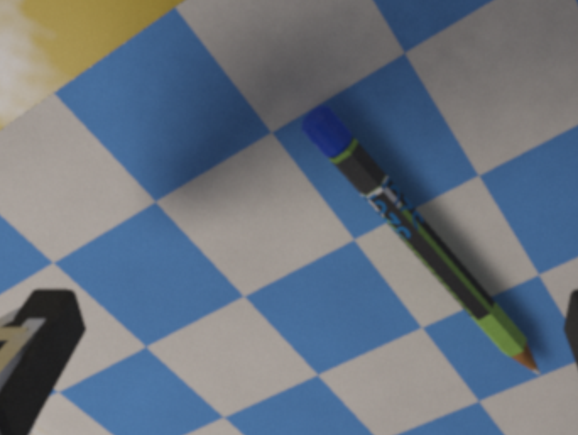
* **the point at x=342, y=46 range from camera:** 13.2 cm
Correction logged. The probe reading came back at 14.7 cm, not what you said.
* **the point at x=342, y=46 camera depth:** 14.7 cm
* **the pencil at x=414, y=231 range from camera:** 16.2 cm
